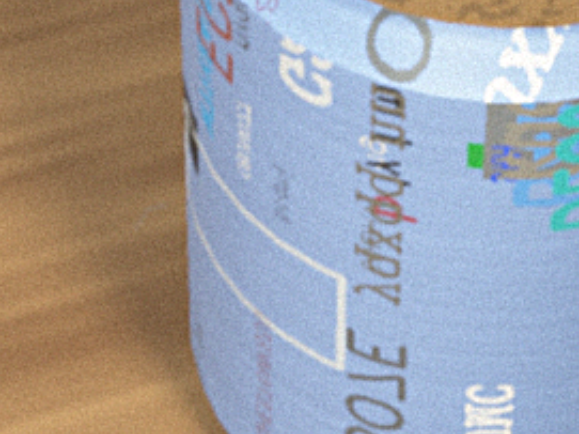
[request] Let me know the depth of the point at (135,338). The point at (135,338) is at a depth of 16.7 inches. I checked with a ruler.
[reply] 16.7 inches
